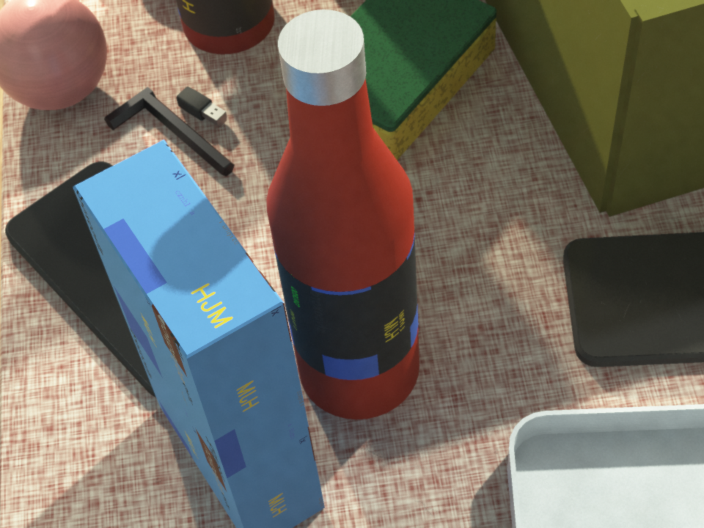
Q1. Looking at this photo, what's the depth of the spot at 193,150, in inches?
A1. 29 inches

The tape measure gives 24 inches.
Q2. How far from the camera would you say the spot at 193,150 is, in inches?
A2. 24 inches

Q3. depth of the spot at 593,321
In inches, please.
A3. 21 inches

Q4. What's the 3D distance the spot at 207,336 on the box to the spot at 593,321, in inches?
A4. 8 inches

